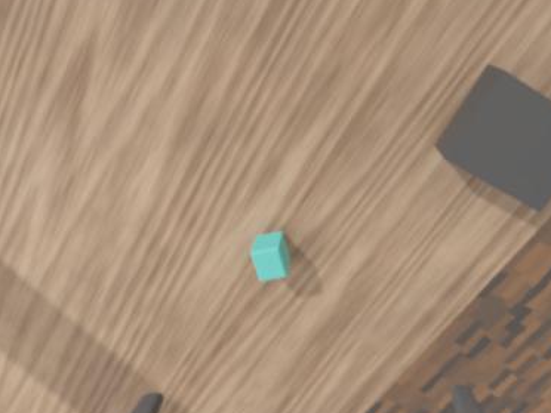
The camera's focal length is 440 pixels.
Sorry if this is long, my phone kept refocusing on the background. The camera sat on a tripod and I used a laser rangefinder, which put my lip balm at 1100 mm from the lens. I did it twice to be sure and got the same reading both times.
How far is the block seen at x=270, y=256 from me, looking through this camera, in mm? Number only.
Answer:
325
